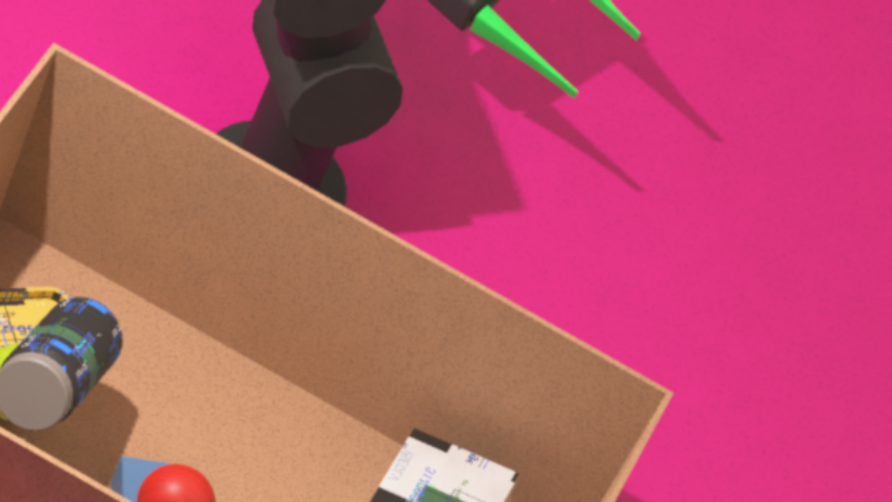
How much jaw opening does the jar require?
0.07m

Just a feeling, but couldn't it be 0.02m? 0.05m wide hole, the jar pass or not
no

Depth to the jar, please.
3.09m

